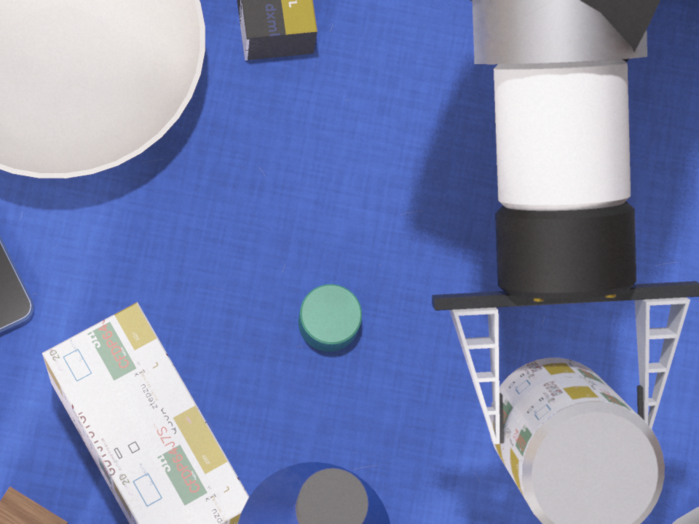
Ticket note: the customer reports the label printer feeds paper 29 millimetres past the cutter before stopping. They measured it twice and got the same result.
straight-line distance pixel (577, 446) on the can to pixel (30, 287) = 406 millimetres
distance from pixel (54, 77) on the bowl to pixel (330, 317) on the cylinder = 229 millimetres
